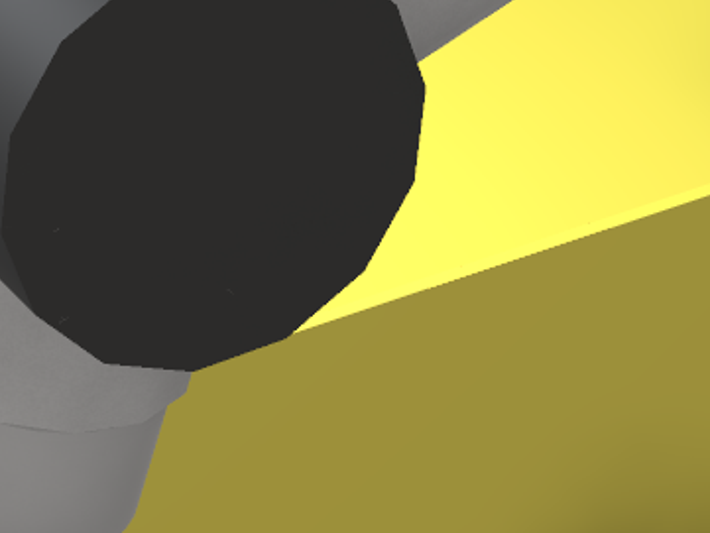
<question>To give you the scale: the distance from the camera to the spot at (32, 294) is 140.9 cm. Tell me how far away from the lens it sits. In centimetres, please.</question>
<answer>140.9 cm.</answer>
